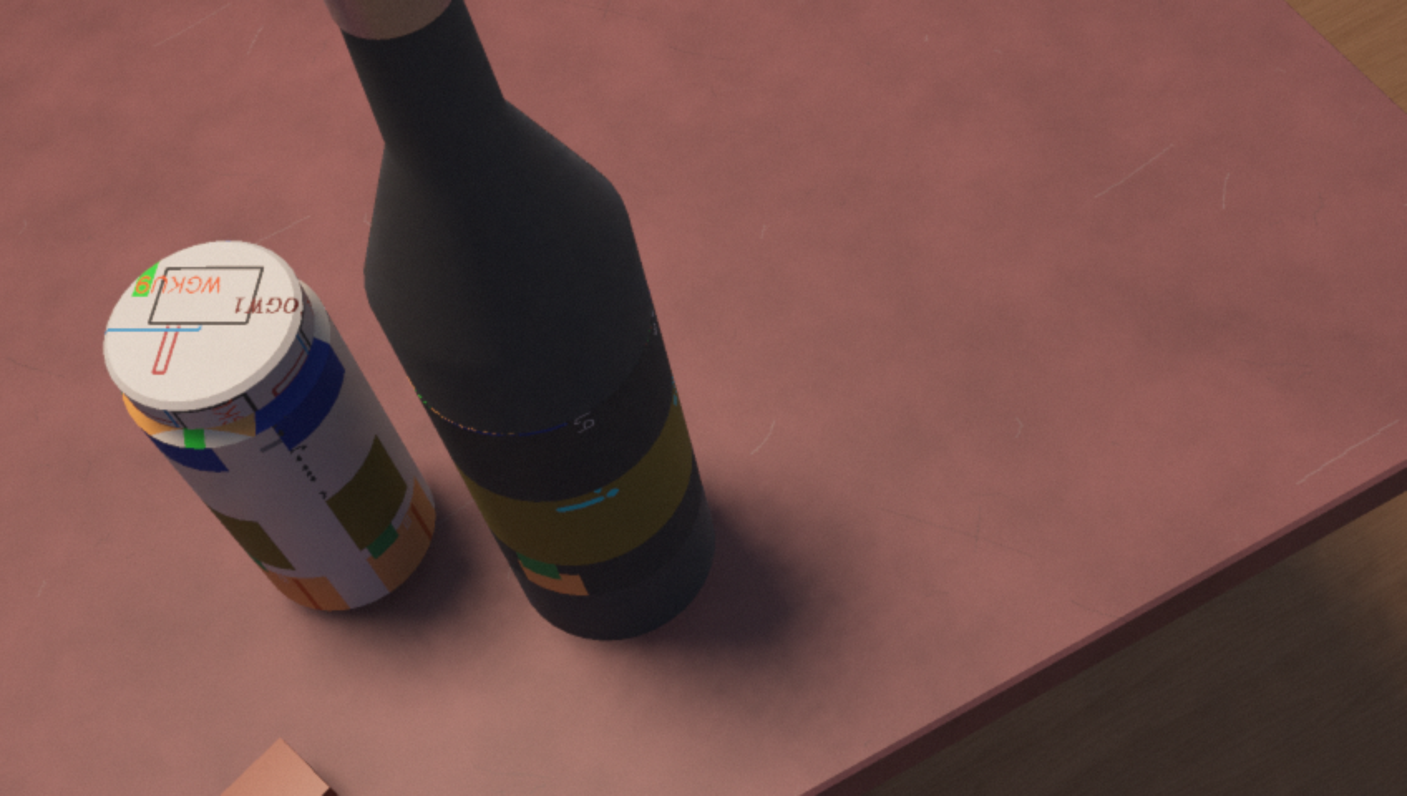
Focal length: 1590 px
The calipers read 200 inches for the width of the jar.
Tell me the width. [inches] 200 inches can't be right. It looks like about 2.6 inches.
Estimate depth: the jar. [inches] roughly 19.3 inches
